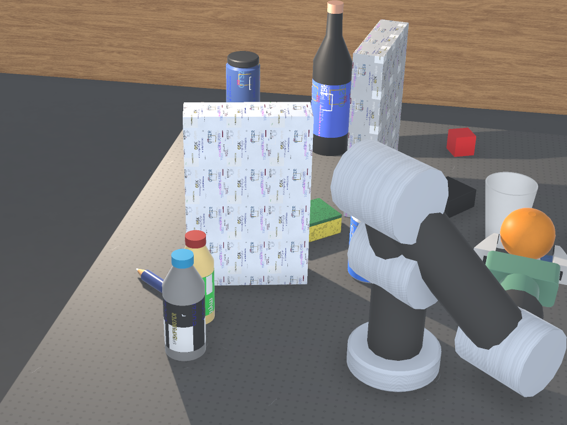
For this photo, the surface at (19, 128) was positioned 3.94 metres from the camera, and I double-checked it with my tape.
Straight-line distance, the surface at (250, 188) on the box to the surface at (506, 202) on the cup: 0.44 metres.
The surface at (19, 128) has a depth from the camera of 3.94 metres.
